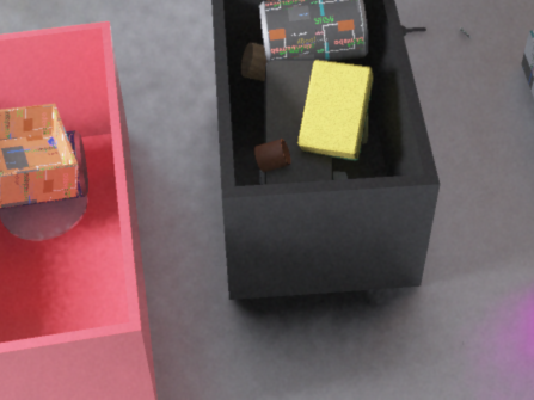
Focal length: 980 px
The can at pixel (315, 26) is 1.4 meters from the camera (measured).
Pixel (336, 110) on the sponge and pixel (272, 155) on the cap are 0.11 meters apart.
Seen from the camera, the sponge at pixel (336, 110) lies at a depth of 1.33 meters.
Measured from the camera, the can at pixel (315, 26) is 1.4 meters away.
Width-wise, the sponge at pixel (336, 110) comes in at 0.08 meters.
